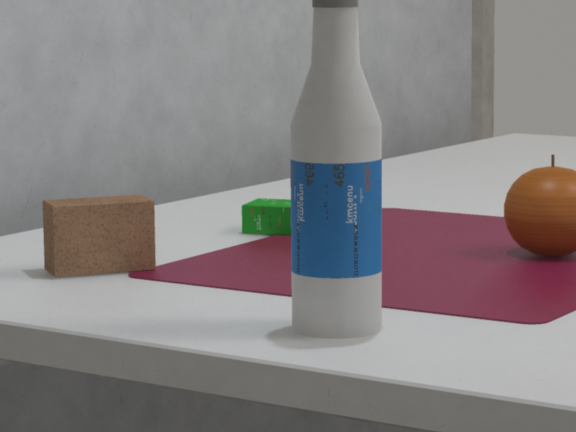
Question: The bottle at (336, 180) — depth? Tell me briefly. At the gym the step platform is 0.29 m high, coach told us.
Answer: It's about 1.11 m away.

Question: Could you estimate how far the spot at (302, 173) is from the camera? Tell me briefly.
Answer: Looks like 1.12 m.

